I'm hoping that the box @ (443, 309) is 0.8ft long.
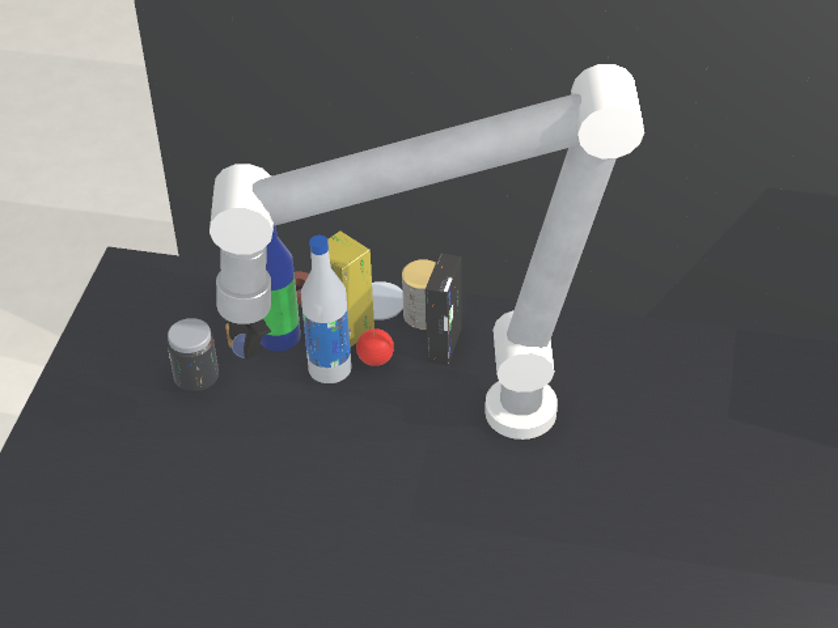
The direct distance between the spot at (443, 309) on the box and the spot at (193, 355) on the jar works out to 1.4ft.
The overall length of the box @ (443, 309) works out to 0.7ft.
